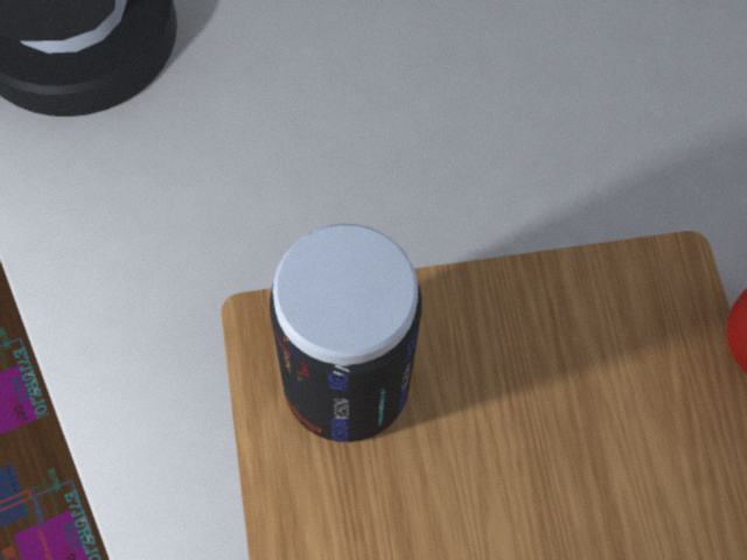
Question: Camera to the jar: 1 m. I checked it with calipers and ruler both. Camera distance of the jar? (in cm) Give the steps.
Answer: Distance = 100.0 cm, as given
Answer: 100.0 cm
